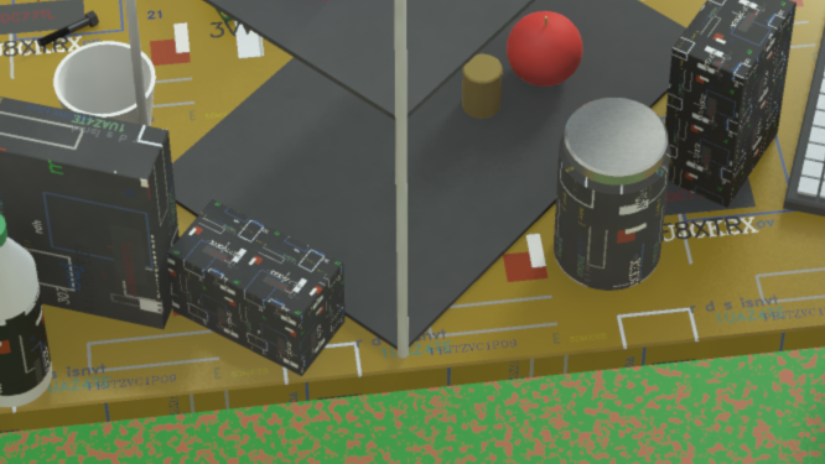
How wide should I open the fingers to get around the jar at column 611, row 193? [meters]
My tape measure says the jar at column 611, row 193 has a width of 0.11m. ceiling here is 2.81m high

0.11m

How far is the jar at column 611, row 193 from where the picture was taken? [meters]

2.84m

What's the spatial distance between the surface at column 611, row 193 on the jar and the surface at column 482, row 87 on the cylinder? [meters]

0.28m

